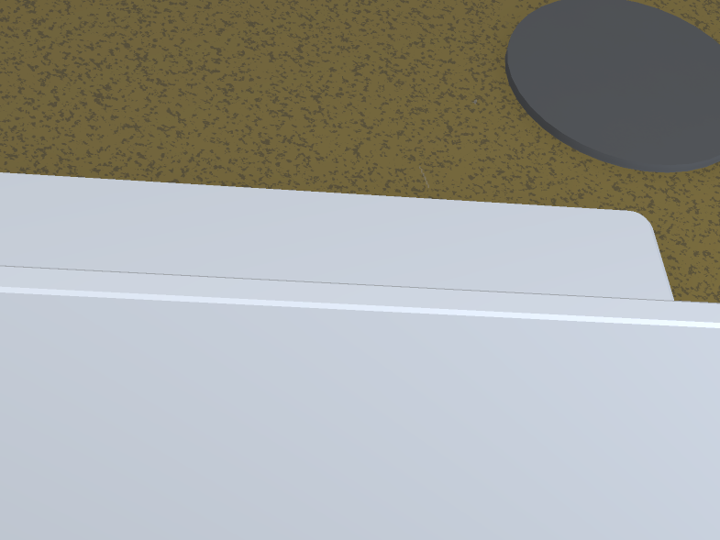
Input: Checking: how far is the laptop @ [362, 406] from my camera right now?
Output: About 68.9 centimetres.
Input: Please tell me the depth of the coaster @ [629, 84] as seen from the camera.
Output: That's 105.2 centimetres.
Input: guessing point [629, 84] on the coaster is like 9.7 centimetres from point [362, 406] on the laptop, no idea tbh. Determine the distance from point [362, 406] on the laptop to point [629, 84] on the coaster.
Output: Around 39.5 centimetres, point to point.
